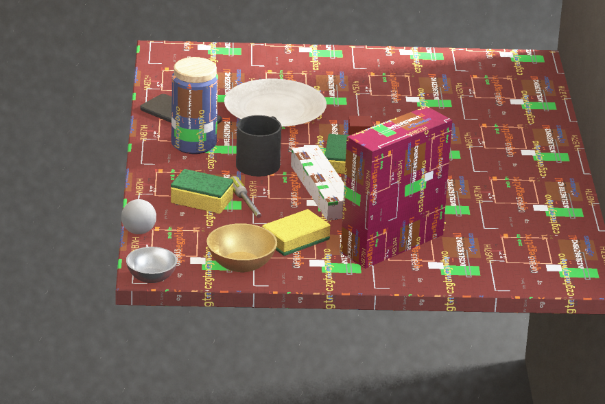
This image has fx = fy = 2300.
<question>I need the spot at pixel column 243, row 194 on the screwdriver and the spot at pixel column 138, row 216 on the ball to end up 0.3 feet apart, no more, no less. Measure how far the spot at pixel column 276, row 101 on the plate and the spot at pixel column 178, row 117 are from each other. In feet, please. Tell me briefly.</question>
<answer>0.9 feet or so.</answer>
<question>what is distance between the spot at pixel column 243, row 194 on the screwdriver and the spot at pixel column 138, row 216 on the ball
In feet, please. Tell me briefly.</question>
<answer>About 0.7 feet apart.</answer>
